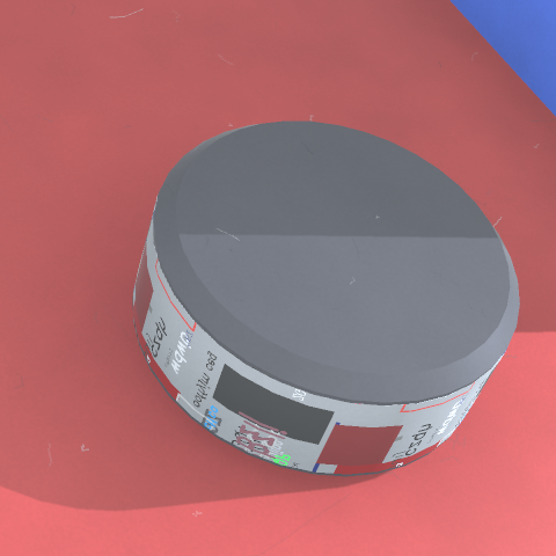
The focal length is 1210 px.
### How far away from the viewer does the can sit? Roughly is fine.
Relative to the camera, the can sits at a depth of 0.25 metres.

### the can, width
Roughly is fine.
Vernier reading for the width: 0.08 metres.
For the can, the width is 0.08 metres.

